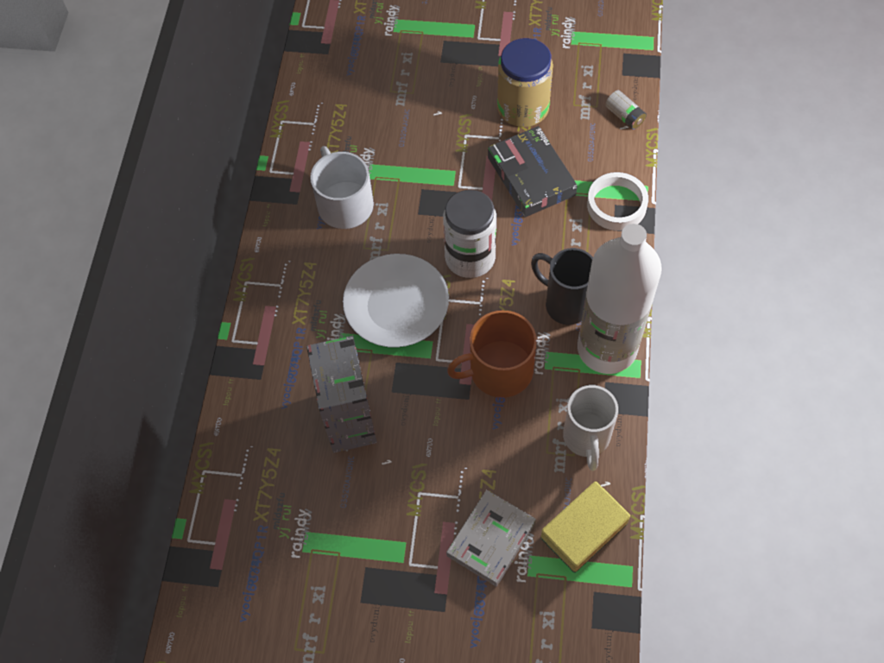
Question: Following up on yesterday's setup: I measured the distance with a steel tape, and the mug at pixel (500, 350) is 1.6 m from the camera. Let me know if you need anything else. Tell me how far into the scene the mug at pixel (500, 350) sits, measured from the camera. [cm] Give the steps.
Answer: Distance from the camera ≈ 160.0 cm (your figure)
Answer: 160.0 cm
